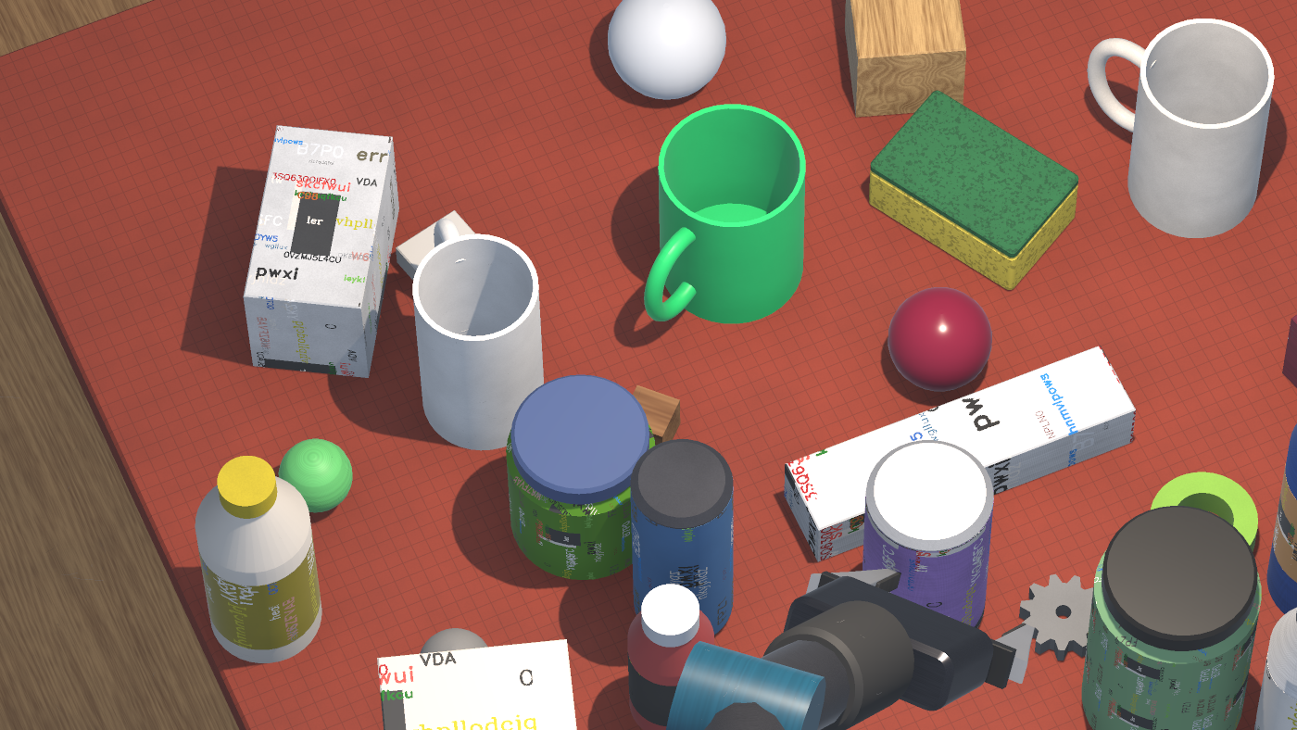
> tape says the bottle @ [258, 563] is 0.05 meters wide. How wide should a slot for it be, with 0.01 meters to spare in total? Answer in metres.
0.06 meters.
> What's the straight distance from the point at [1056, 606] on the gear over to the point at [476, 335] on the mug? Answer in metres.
0.3 meters.
